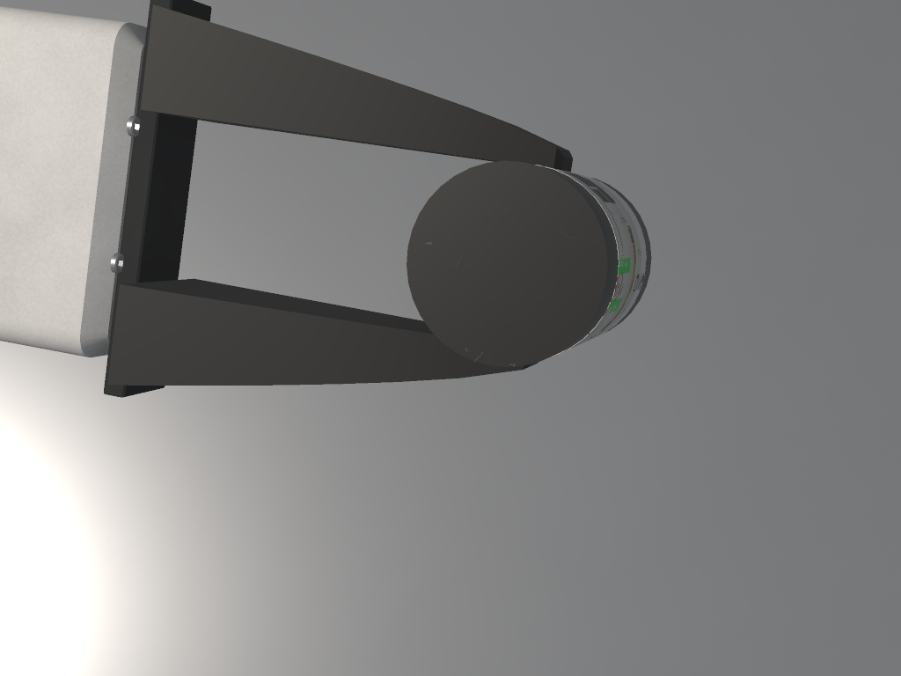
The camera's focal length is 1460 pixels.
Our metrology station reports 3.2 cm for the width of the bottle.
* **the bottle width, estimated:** 3.2 cm.
